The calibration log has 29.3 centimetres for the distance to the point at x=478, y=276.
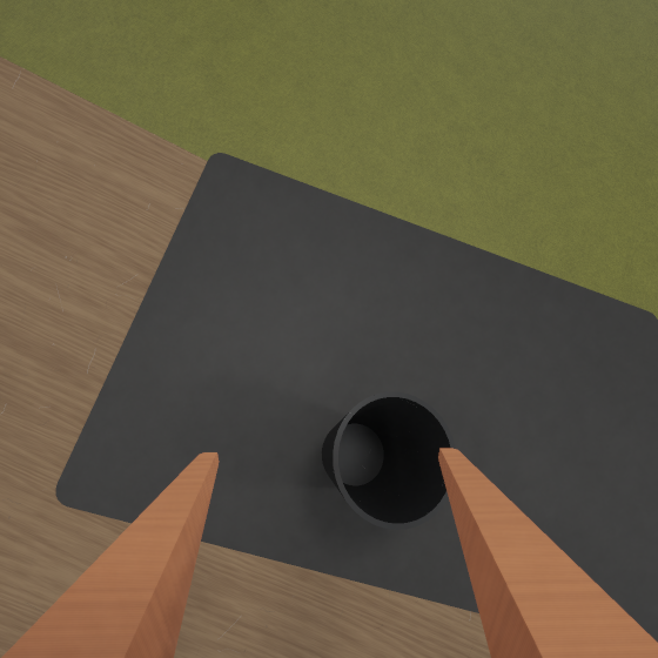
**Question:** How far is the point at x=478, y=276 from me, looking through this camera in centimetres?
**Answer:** 29.3

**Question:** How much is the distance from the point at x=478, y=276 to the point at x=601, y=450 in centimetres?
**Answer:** 14.5

